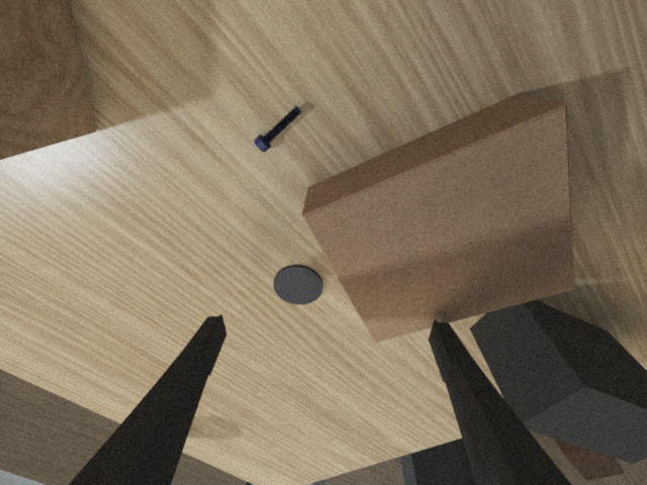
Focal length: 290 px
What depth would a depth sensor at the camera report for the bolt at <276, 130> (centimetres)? Approximately 10.1 centimetres
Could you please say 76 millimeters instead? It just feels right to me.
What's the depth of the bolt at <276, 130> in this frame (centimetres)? Approximately 10.1 centimetres
